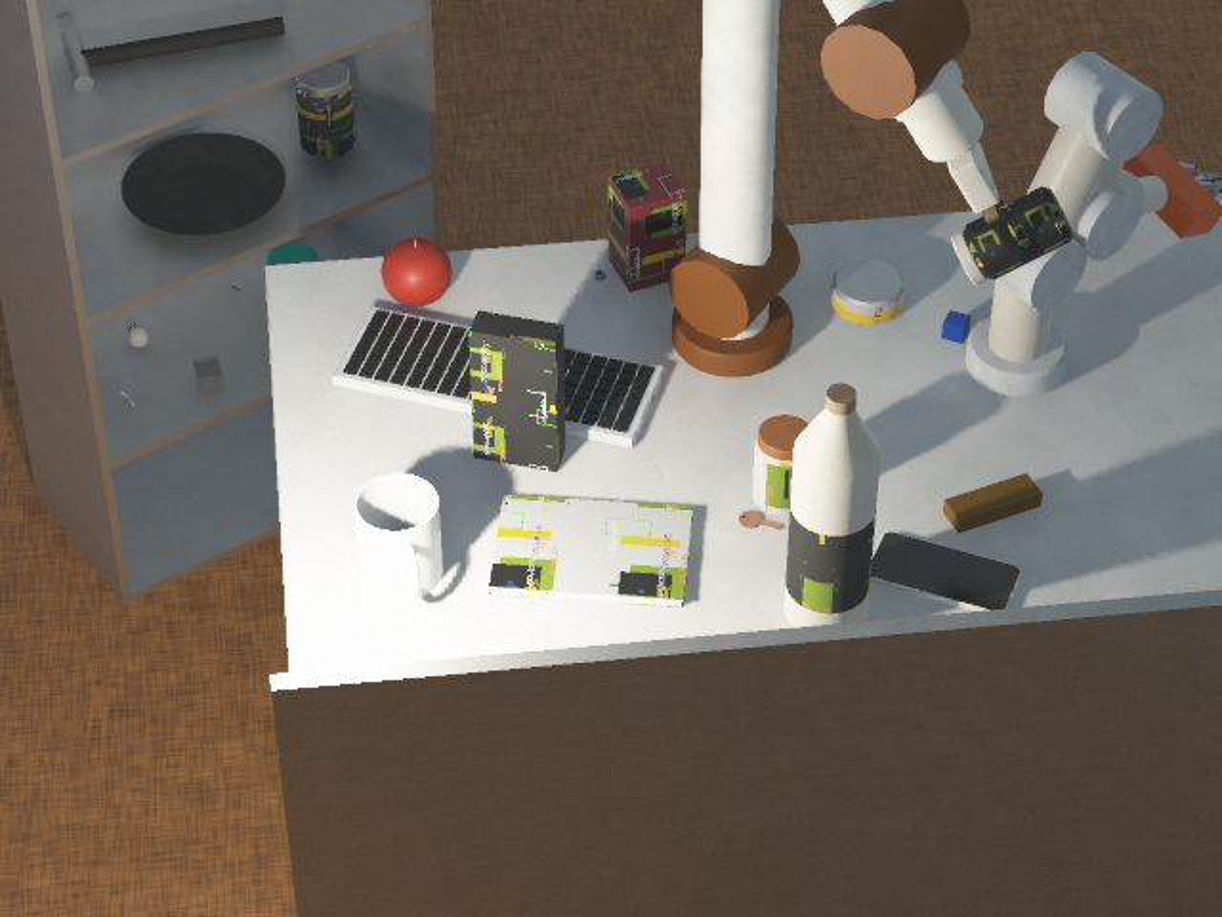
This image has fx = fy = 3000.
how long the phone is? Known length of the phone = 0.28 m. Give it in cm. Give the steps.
Physical size = 28.0 cm, as given
No estimate is needed, so the answer is 28.0 cm.
